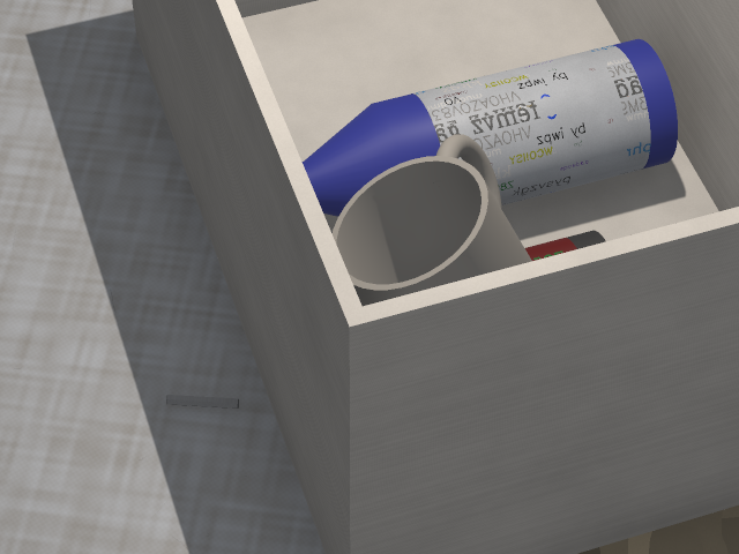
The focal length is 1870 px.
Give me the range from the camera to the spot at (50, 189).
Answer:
around 0.975 meters
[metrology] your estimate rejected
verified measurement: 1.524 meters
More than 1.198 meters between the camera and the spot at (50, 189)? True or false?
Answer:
true
